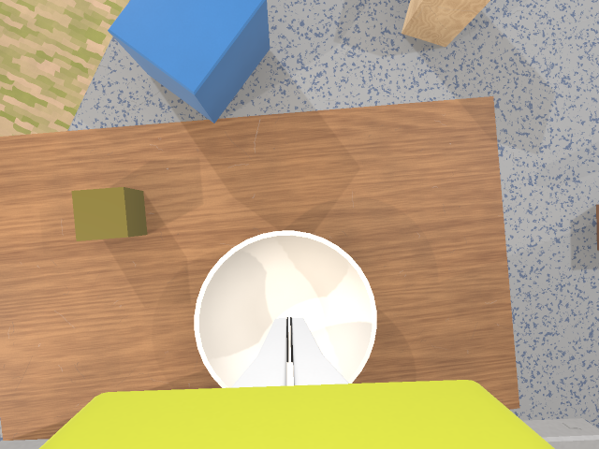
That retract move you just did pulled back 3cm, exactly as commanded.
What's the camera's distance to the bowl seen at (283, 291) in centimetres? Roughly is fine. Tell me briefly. It's about 25cm away.
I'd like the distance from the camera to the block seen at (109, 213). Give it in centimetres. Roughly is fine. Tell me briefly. Depth: 21cm.
